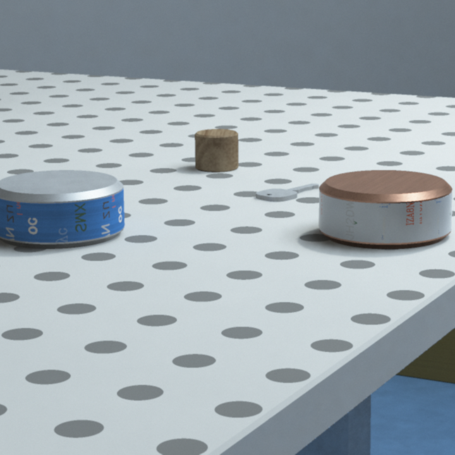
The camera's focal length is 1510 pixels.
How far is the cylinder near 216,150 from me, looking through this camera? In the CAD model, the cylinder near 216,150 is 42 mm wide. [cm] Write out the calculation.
Actual span = 4.2 cm (your figure)
Edges: (195, 150), (237, 150)
Span in pixels = 237 - 195 = 42 px
Distance = focal length * actual span / span in pixels = 1510 * 4.2 / 42 = 151.0 cm
